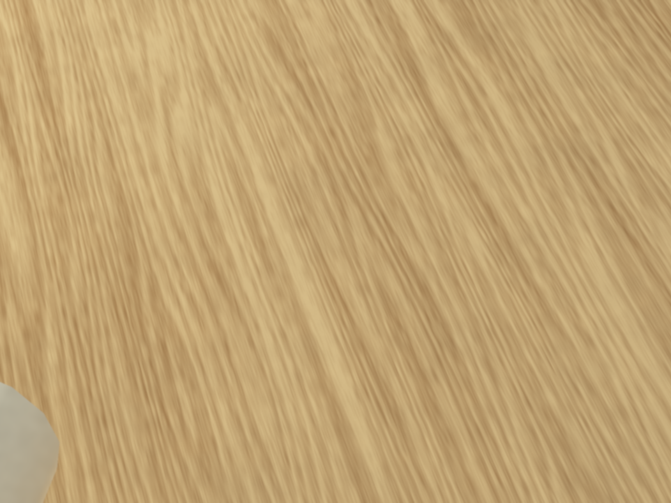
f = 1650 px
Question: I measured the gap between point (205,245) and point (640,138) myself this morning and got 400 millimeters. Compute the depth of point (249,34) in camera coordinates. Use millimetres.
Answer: Roughly 1602 millimeters.

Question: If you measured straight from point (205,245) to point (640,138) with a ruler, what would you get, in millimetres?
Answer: 400 millimeters.

